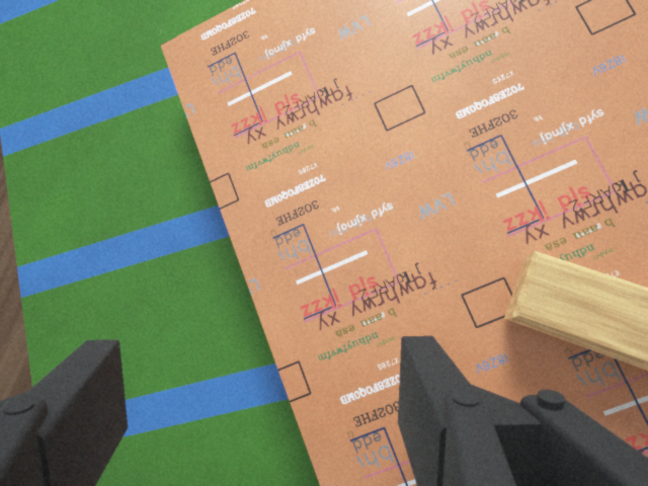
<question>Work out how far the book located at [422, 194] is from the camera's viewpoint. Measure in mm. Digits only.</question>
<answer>153</answer>
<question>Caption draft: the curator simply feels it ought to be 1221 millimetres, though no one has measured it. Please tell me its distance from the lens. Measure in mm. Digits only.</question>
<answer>153</answer>
